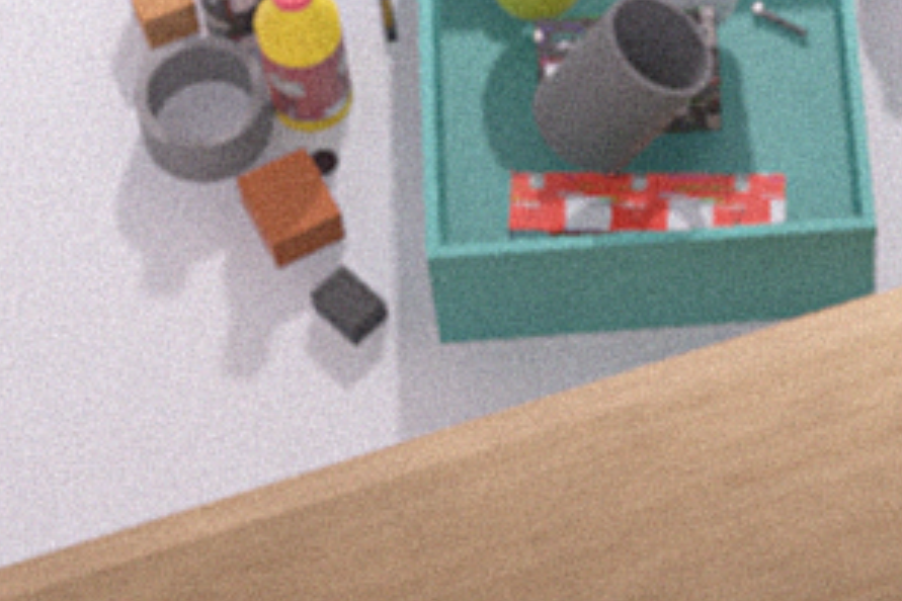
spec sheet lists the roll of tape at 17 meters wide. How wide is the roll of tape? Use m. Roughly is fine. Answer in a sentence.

That 17 meters doesn't fit this picture. I'd estimate 0.1 meters.

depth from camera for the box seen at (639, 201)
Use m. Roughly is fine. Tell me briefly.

Estimated at 2.9 meters.

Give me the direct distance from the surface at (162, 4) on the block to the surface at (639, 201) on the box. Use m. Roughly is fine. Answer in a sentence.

It comes to 0.4 meters.

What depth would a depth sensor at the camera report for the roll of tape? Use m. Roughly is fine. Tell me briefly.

Roughly 3 meters from the viewpoint.

